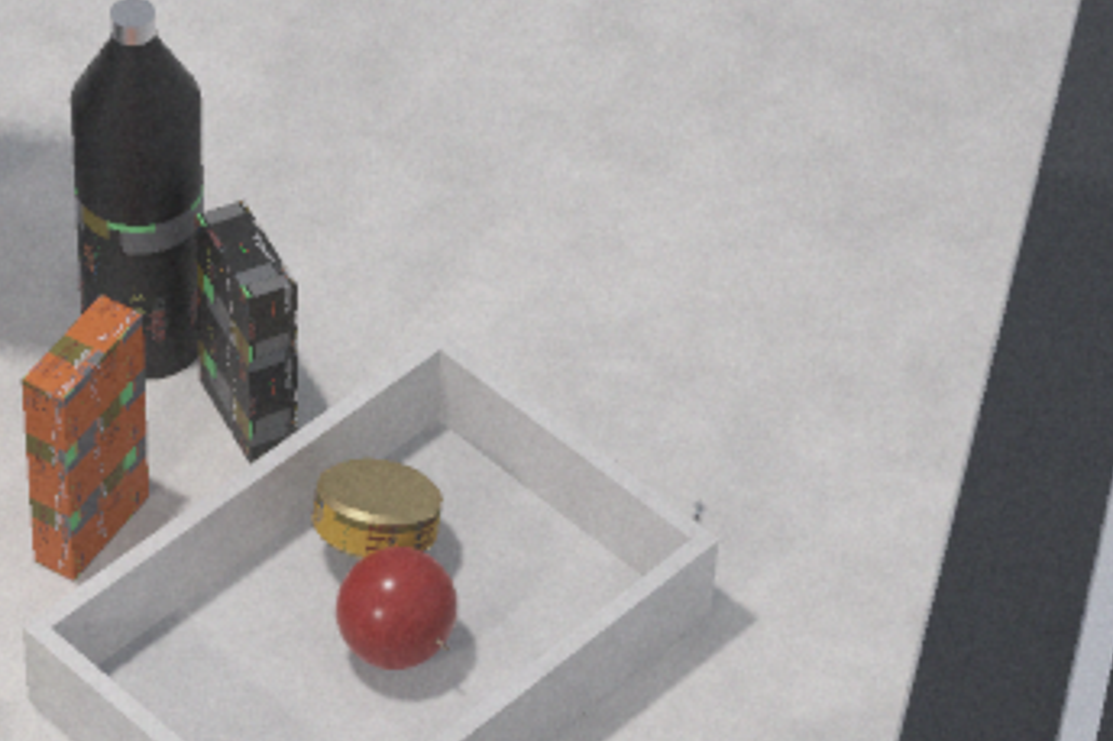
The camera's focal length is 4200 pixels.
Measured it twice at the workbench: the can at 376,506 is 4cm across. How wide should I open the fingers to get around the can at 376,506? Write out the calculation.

Real span ≈ 4.0 cm, as given
So the width is 4.0 cm.
